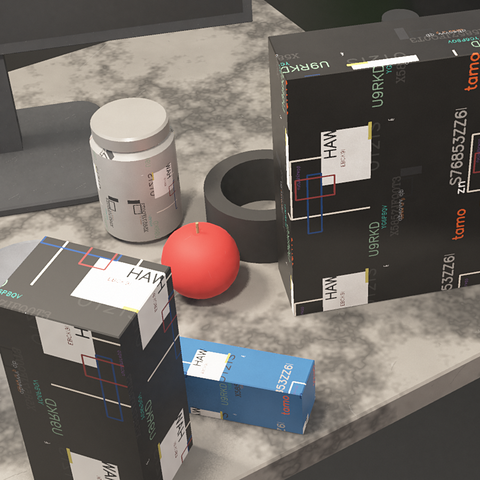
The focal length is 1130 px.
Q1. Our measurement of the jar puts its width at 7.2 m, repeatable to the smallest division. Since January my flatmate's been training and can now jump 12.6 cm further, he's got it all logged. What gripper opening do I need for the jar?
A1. It looks closer to 7.2 cm, so I'd double-check that 7.2 m.

